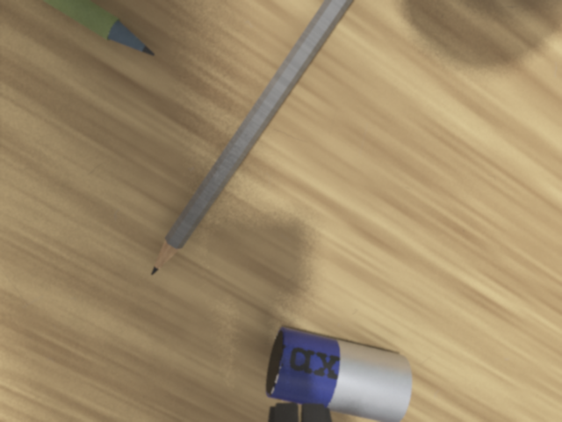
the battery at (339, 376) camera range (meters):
0.178
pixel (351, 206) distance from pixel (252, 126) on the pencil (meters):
0.048
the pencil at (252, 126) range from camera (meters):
0.167
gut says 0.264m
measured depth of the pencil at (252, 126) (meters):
0.167
